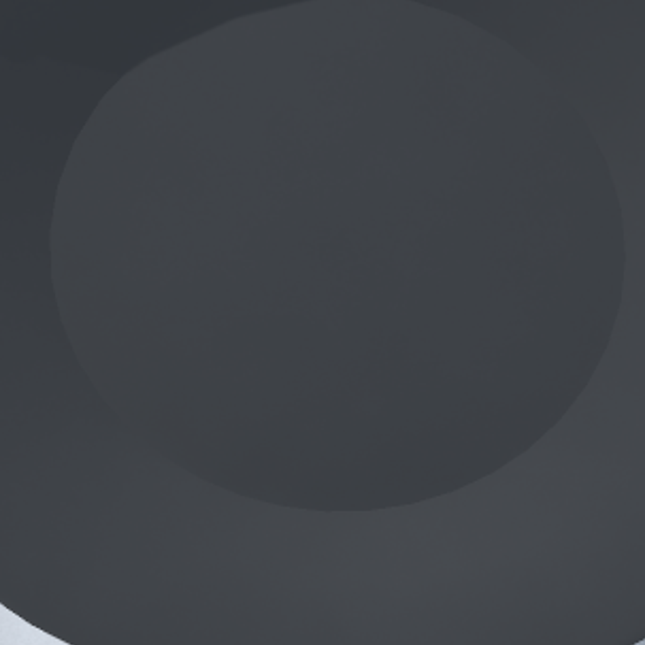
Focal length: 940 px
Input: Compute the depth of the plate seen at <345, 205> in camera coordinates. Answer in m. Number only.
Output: 0.161
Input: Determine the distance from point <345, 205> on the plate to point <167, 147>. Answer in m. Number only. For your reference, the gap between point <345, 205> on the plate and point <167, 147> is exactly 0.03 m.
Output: 0.03
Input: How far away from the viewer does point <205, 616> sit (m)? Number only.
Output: 0.184
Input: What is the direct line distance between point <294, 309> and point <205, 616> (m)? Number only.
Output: 0.066
